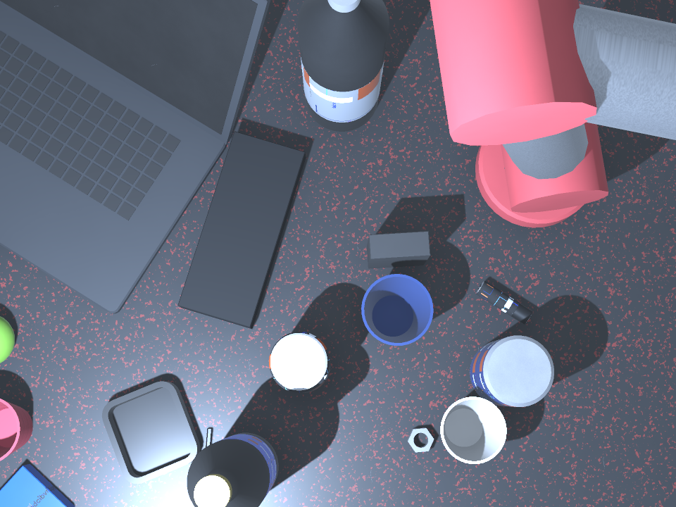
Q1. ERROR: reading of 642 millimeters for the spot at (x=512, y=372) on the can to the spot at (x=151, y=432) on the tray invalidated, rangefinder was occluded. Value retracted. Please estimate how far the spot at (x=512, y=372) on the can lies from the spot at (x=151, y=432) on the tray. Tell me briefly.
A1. About 411 millimeters.

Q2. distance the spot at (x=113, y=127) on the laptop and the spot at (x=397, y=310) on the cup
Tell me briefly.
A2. Around 395 millimeters, point to point.

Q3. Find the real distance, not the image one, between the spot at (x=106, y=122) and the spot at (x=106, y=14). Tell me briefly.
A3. 127 millimeters or so.

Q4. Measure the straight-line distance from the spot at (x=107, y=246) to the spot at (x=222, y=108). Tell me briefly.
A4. They're about 208 millimeters apart.

